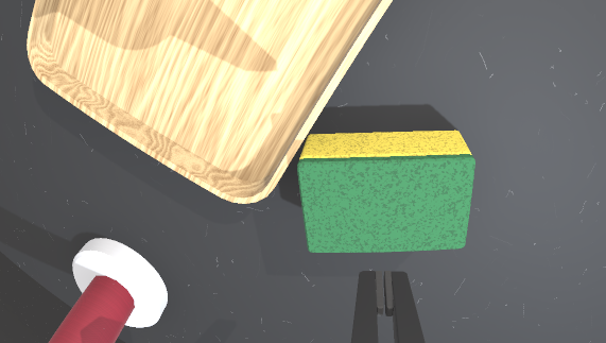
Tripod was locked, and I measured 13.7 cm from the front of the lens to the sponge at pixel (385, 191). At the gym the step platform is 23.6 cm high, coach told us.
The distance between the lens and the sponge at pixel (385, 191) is 13.7 cm.
